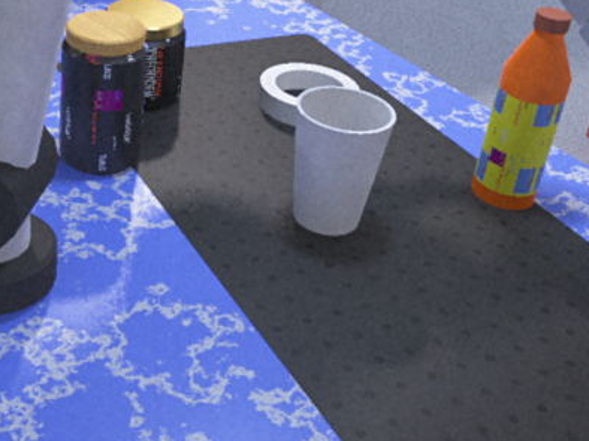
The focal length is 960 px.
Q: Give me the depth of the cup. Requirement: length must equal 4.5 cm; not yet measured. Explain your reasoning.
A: Actual size ≈ 12.7 cm
Opposite edges: (341, 234), (346, 88)
Apparent size = √((346 - 341)² + (234 - 88)²) = 146 px
Depth = focal length × actual size / apparent size = 960 × 12.7 / 146 = 83.5 cm
